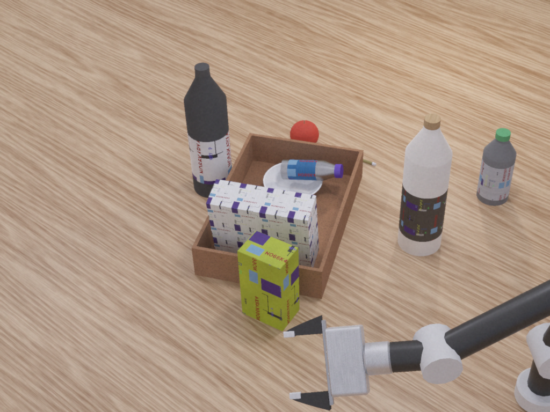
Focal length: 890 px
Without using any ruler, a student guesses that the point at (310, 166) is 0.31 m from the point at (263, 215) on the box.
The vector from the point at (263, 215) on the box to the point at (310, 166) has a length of 0.28 m.
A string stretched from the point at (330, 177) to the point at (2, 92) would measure 0.93 m.
